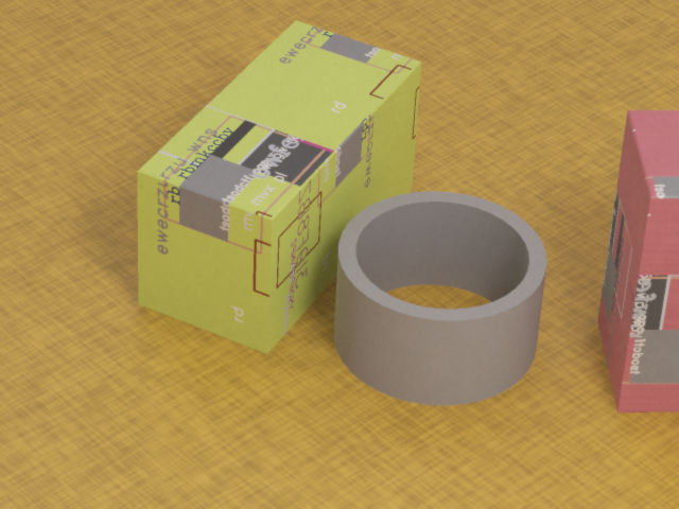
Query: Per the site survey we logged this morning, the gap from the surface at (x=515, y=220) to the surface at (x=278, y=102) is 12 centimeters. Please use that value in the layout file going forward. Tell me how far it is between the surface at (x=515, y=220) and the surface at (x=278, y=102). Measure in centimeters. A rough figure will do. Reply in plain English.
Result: 12 centimeters, going by the figure you gave.
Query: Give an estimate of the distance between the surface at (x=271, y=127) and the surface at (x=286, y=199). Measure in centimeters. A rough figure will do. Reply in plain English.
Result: I get 5 centimeters.
